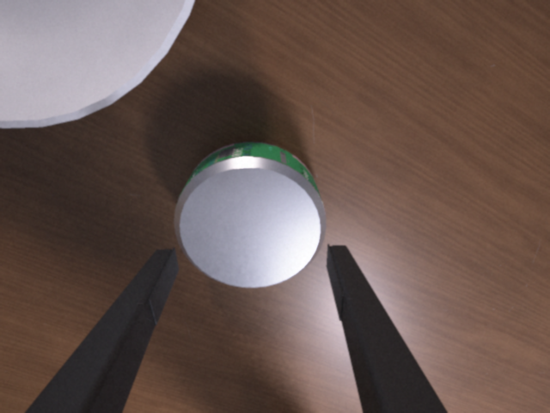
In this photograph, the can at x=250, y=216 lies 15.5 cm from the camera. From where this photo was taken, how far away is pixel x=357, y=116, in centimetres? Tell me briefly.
Along the camera's viewing axis, pixel x=357, y=116 is 16.5 cm out.
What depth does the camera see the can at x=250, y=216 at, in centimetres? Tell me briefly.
In camera coordinates, the can at x=250, y=216 has a depth of 15.5 cm.
